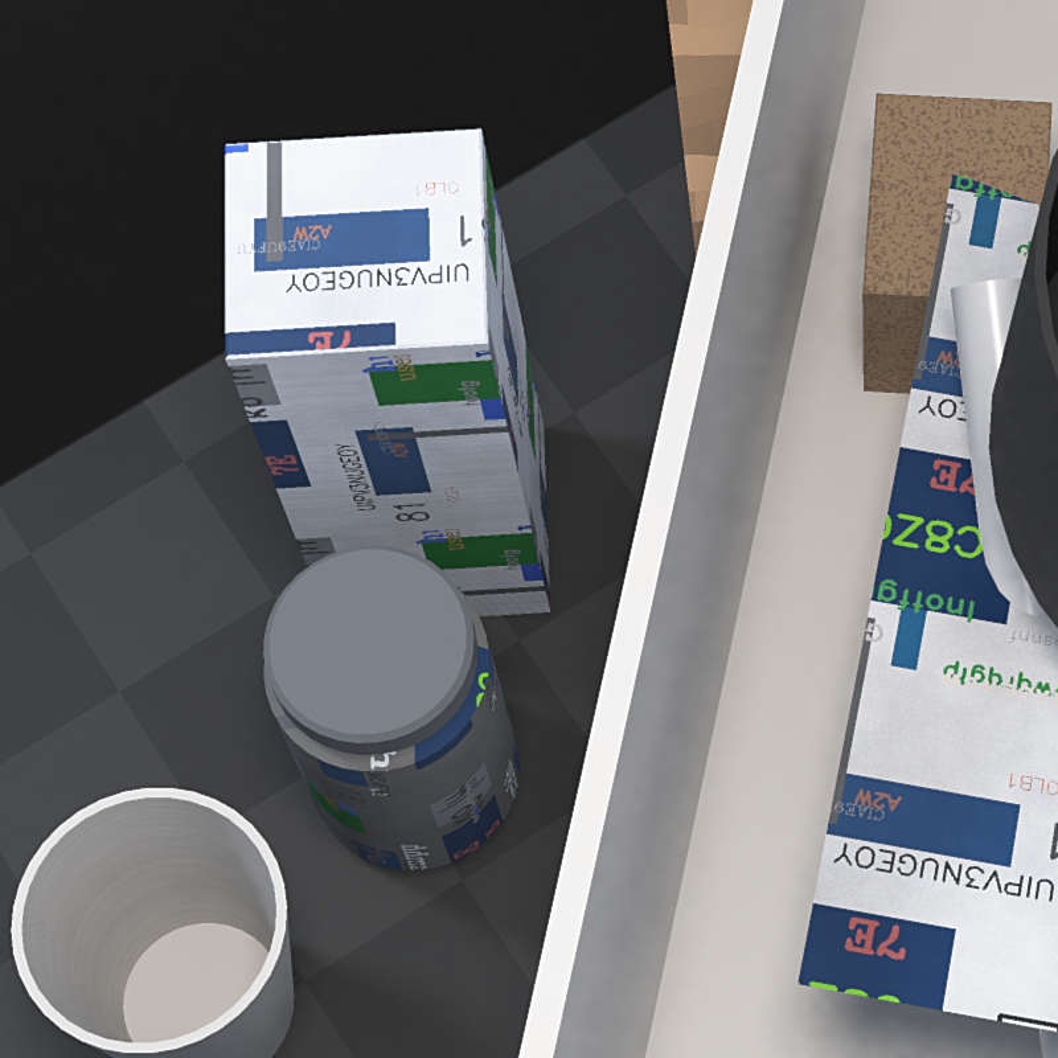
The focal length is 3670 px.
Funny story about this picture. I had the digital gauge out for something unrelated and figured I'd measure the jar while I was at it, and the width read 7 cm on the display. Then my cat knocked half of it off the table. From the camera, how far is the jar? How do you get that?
Actual span: about 7.0 cm (from the question)
Opposite edges: (287, 743), (496, 673)
Span in pixels = sqrt((496 - 287)^2 + (743 - 673)^2) = 220 px
Distance from the camera = focal length * actual span / span in pixels = 3670 * 7.0 / 220 = 116.8 cm
